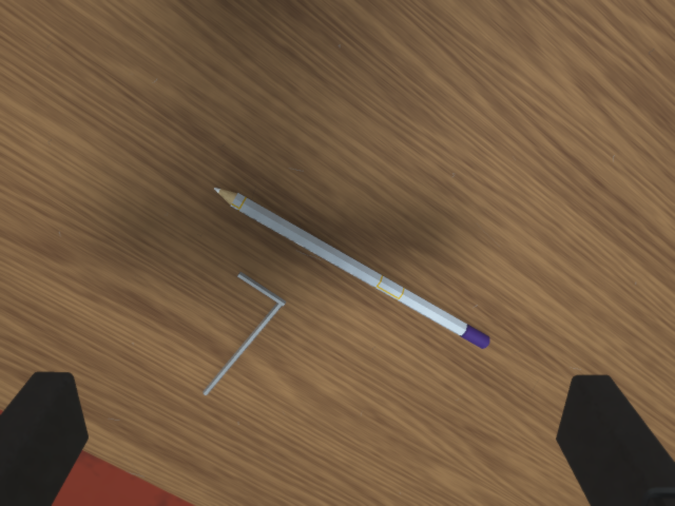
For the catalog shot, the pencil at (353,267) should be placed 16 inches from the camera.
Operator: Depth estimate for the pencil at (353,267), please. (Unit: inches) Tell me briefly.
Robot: Roughly 9.2 inches from the viewpoint.
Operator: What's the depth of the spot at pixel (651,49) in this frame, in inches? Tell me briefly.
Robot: Roughly 7.9 inches.
